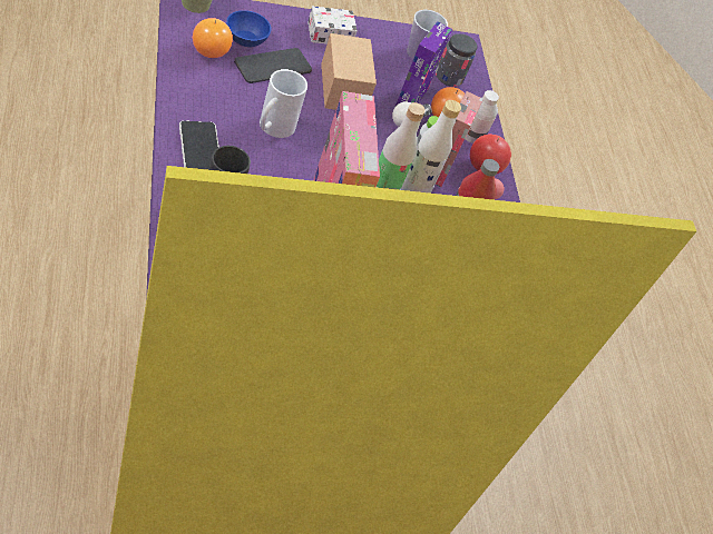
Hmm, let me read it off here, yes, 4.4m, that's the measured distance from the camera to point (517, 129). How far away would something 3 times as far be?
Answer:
13.2m
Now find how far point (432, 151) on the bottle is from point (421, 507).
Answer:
around 0.97m
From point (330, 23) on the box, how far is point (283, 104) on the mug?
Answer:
around 0.42m
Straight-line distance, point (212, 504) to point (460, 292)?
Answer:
around 1.02m
